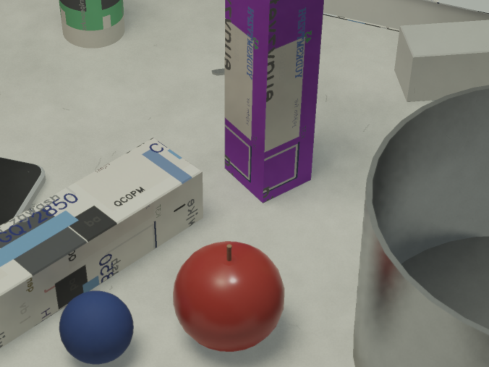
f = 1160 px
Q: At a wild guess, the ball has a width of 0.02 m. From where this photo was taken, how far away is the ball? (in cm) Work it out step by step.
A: True size ≈ 3.9 cm
Endpoints: (59, 327), (133, 327)
Size in the image = 133 - 59 = 74 px
Distance = focal length · true size / size in the image = 1160 · 3.9 / 74 = 61.1 cm
